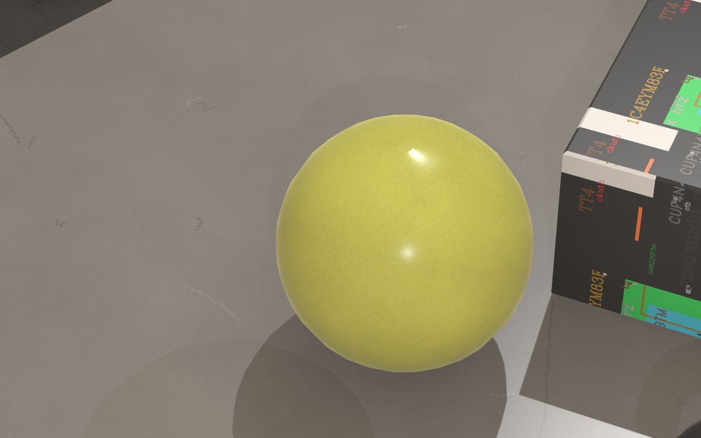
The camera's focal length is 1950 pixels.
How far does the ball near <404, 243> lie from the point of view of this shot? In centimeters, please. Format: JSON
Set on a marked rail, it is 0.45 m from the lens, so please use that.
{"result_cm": 45}

